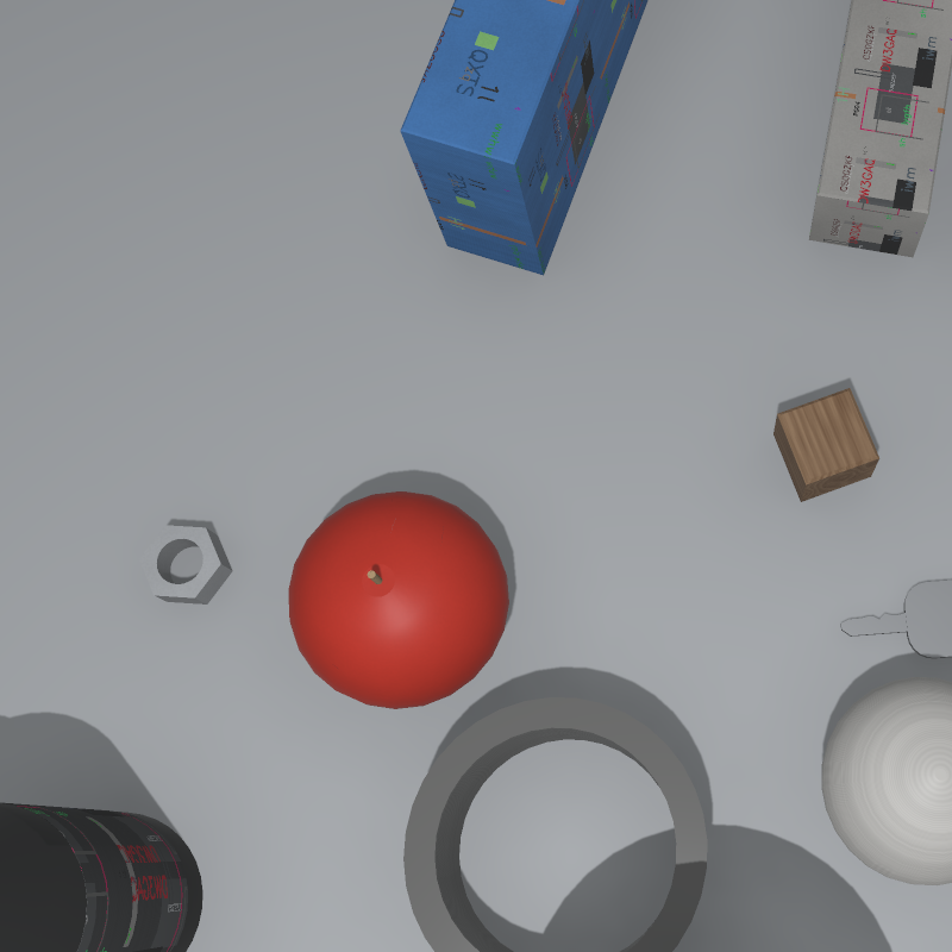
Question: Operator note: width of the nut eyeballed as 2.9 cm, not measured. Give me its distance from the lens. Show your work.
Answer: Physical size ≈ 2.9 cm
Endpoints: (153, 541), (217, 589)
Apparent size = √((217 − 153)² + (589 − 541)²) = 80 px
Focal length ≈ 1420 px
Distance = focal length × physical size / apparent size = 1420 × 2.9 / 80 = 51.5 cm
